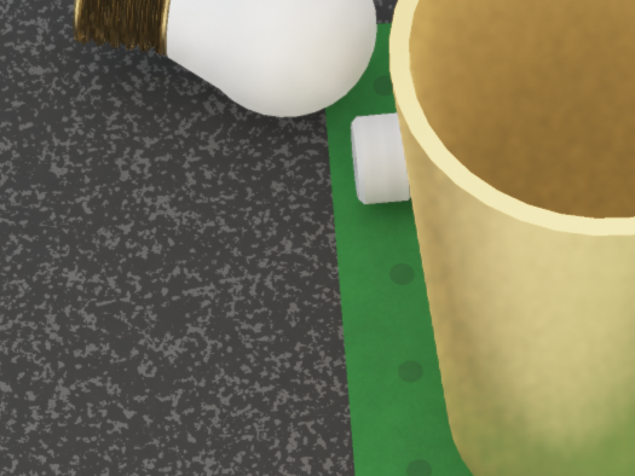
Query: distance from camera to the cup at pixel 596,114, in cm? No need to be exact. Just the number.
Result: 89
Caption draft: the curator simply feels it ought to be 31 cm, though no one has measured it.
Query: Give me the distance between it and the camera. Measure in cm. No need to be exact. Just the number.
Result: 89
